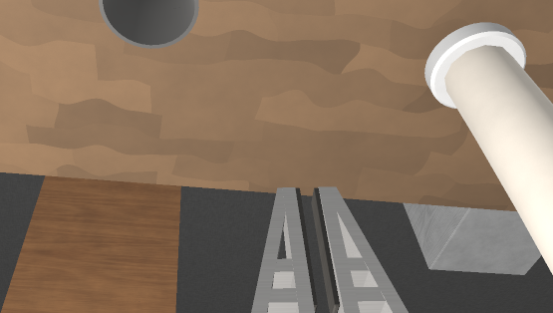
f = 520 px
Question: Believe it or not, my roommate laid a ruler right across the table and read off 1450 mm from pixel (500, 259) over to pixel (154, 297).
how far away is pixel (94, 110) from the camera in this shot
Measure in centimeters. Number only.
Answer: 66

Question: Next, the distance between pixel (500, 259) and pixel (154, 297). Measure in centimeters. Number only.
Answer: 145

